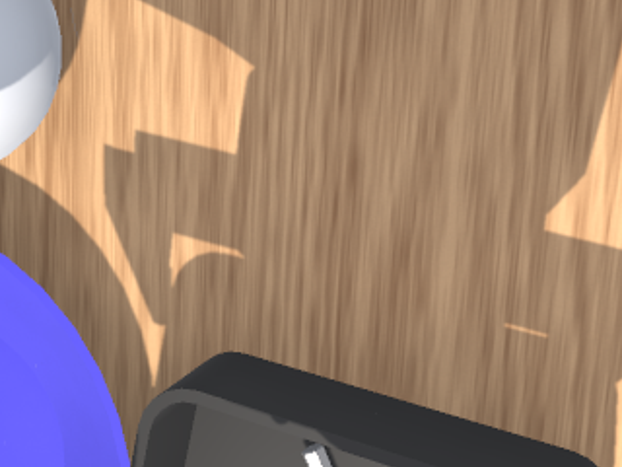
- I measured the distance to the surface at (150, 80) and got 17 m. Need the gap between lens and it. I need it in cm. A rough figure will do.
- About 17 cm, going by the photo. Is 17 m a typo?
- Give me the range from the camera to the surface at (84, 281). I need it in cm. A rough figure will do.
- ~18 cm
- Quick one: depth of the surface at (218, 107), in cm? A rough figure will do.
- ~17 cm
